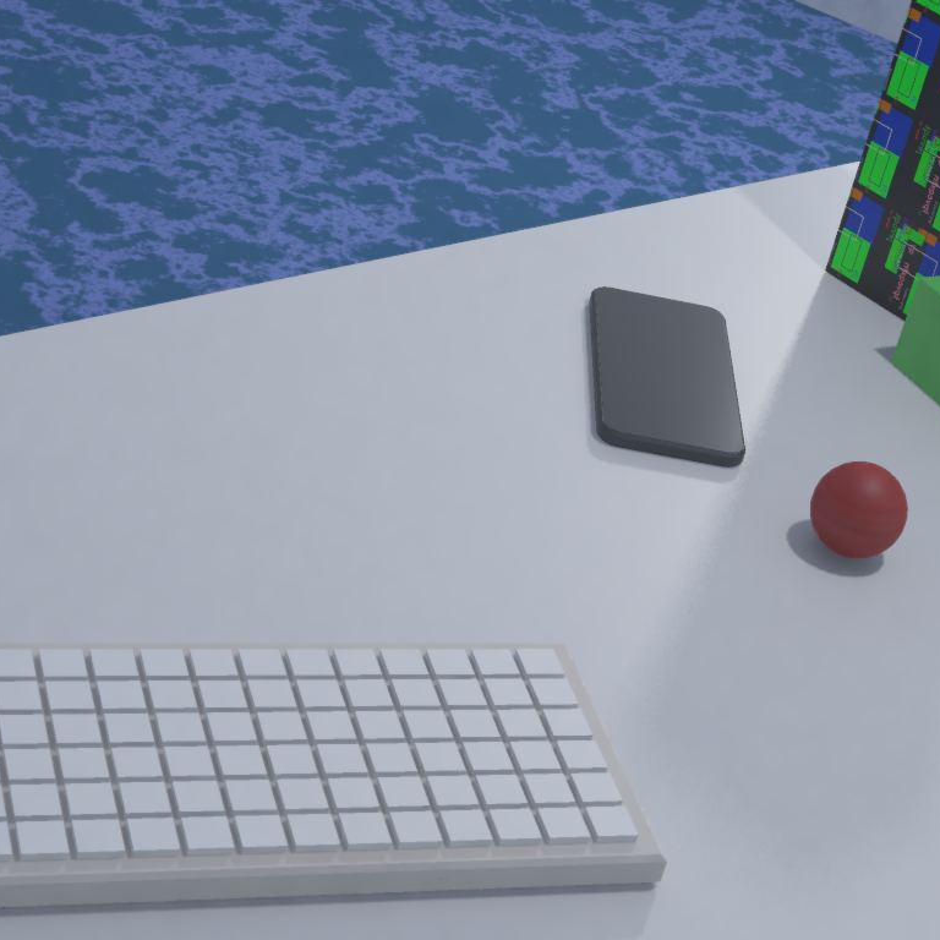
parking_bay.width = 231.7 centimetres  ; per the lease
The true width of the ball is 4.4 centimetres.
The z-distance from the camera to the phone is 121.6 centimetres.
